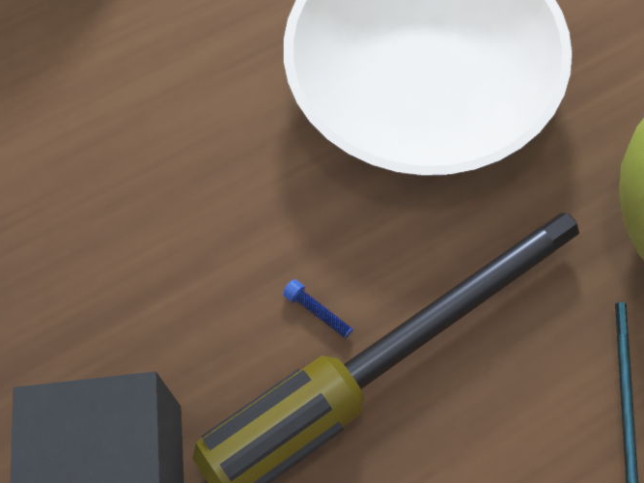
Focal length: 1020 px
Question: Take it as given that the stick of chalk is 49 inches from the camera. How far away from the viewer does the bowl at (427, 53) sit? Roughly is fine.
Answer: approximately 13 inches

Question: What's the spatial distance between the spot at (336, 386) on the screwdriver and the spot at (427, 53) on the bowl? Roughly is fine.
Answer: approximately 5 inches

